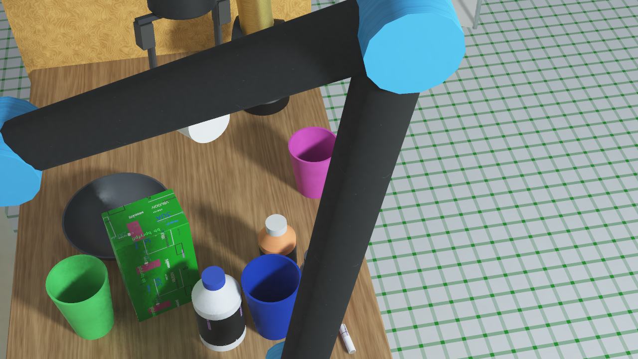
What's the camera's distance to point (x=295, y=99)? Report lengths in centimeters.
144.1cm
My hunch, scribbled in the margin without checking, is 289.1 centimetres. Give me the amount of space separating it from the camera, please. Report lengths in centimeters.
144.1cm
